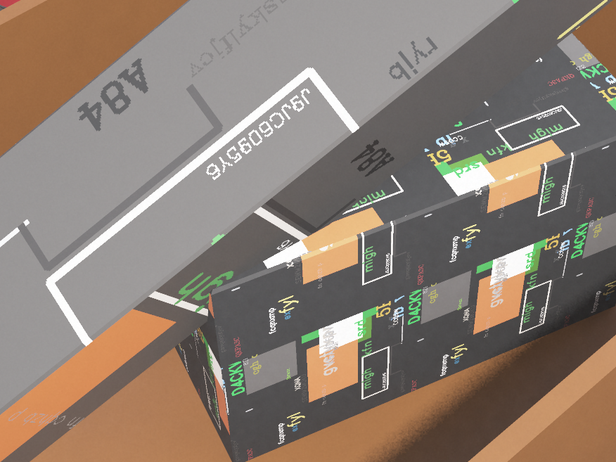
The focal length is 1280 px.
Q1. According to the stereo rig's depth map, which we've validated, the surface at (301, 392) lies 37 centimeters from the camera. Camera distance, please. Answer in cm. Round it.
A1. 37 centimeters

